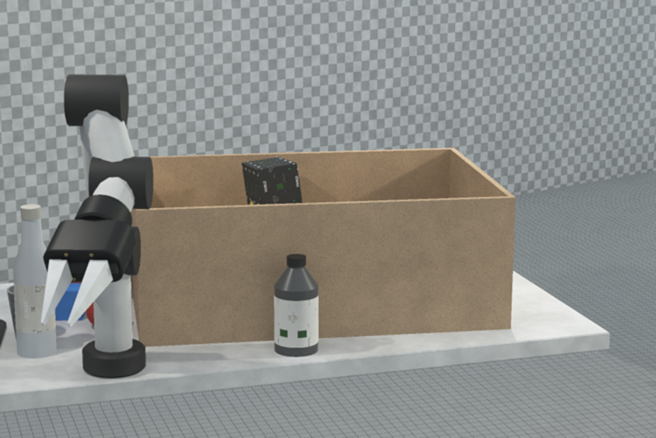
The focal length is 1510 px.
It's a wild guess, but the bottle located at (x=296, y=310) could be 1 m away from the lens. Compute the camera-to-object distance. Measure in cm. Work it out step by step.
Physical size ≈ 6.7 cm
Edges: (274, 305), (318, 305)
Size in the image = 318 - 274 = 44 px
Depth = focal length × physical size / size in the image = 1510 × 6.7 / 44 = 229.9 cm
